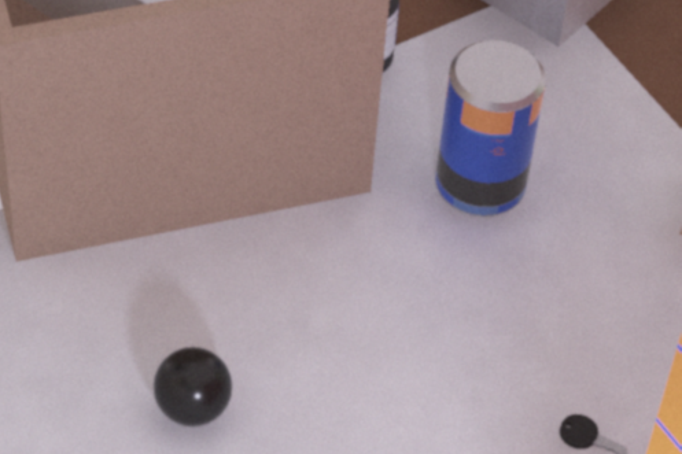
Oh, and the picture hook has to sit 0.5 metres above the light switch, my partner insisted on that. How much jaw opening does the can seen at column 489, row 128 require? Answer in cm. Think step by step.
Distance from the camera ~ 151.8 cm
Endpoints: (442, 122), (535, 135)
Size in the image = sqrt((535 - 442)**2 + (135 - 122)**2) = 94 px
Focal length ~ 2190 px
Actual size = distance from the camera * size in the image / focal length = 151.8 * 94 / 2190 = 6.5 cm
